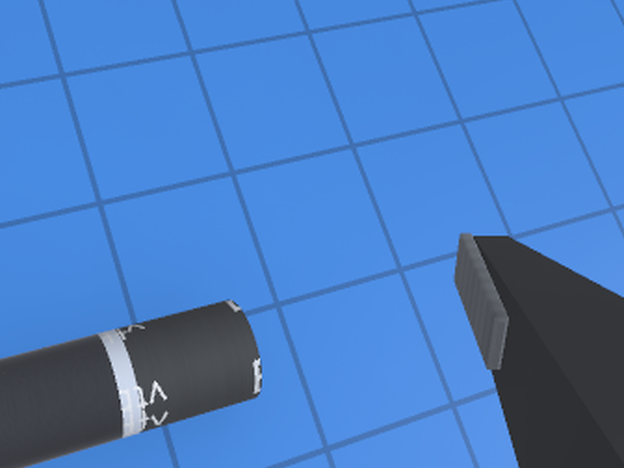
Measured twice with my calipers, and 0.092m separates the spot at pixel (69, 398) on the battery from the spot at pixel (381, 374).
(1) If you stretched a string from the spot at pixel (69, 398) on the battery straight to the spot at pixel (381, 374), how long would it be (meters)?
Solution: Straight line: 0.092m.
